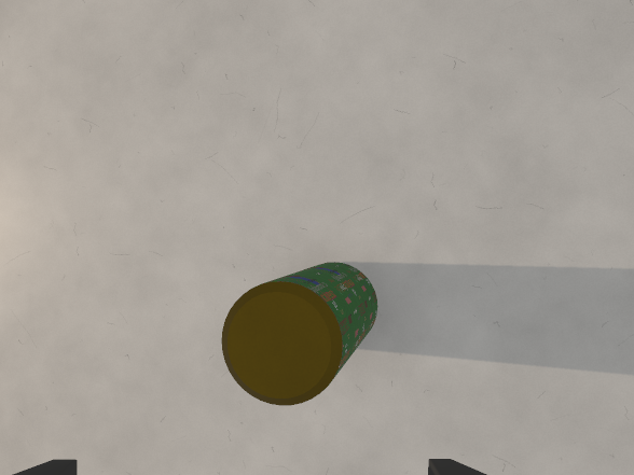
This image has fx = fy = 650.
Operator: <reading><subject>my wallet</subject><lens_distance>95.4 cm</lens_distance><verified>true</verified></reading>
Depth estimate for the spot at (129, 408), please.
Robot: around 43.3 cm
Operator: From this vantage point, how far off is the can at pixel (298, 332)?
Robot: around 27 cm
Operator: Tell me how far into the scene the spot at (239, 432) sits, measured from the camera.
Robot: around 41.8 cm
